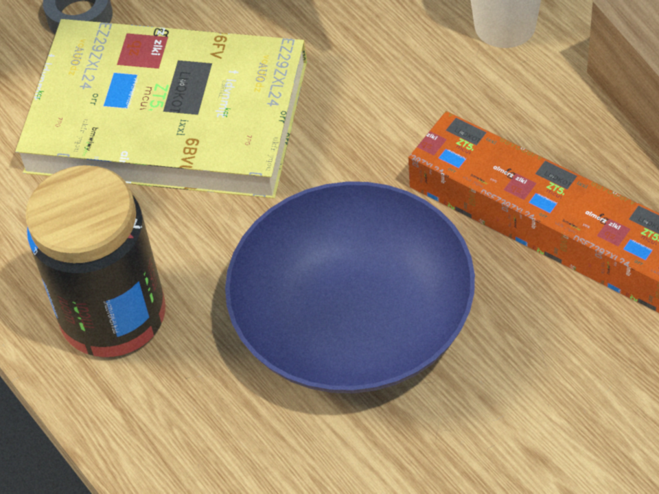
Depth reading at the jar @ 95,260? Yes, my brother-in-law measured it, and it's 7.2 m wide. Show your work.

7.2 m can't be right, so I'll go by the picture.
Physical span ≈ 7.2 cm
Edge pixels: (42, 279), (149, 243)
Span in the image = √((149 − 42)² + (279 − 243)²) = 113 px
Focal length ≈ 1730 px
Depth = focal length × physical span ÷ span in the image = 1730 × 7.2 ÷ 113 = 110.2 cm
